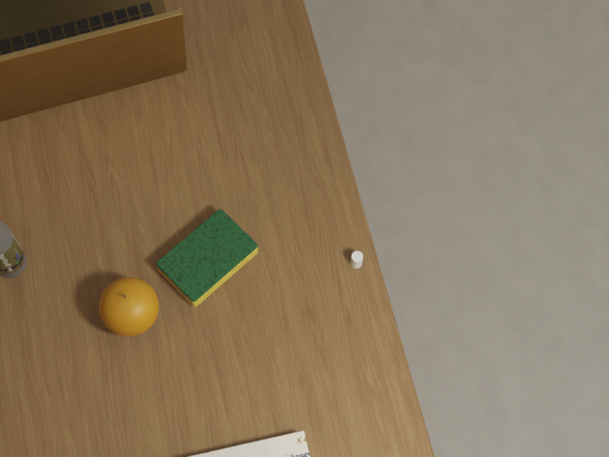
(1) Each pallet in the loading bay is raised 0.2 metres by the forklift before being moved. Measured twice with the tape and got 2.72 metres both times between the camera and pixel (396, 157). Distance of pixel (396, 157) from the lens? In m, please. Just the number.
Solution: 2.72
